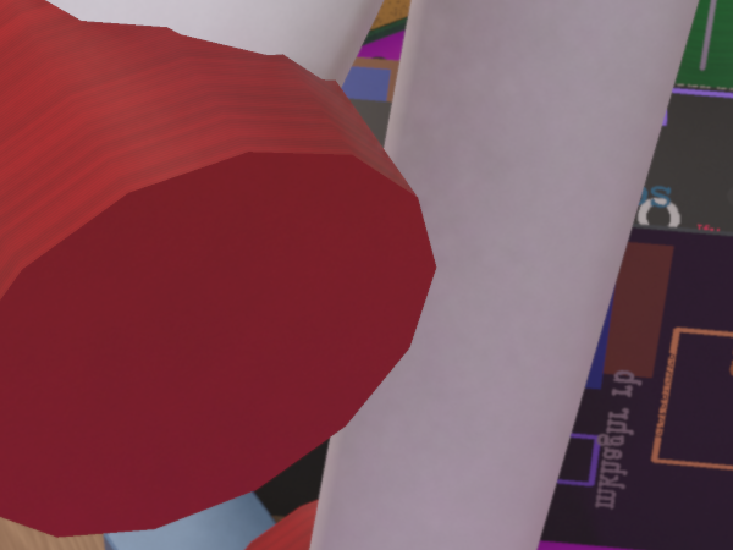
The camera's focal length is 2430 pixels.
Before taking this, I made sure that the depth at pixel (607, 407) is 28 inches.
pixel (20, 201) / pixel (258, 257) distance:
1.1 inches.
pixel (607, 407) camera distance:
28 inches.
